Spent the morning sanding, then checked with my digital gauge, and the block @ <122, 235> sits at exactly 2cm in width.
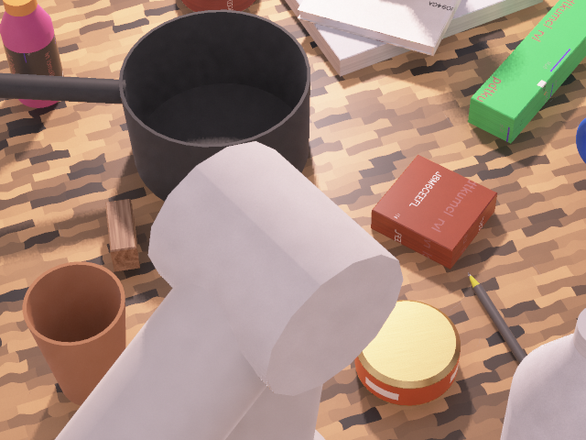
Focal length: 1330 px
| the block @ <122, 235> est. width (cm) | 2 |
